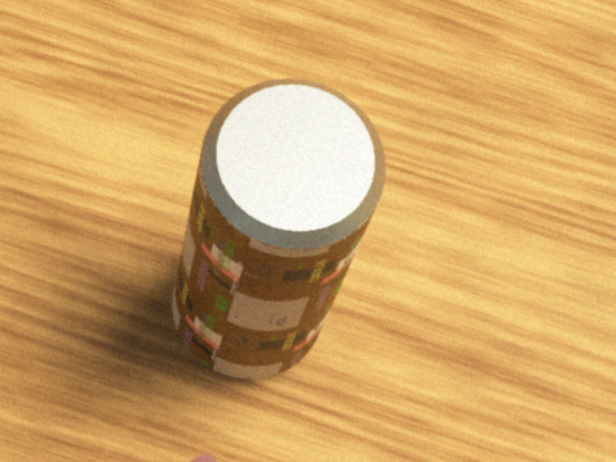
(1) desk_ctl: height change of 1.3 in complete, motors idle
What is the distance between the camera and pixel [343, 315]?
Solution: 25.1 in.
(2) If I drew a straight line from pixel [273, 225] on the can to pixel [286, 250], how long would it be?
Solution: That's roughly 0.3 in.
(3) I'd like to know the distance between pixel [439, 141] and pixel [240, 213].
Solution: Somewhere around 7.1 in.
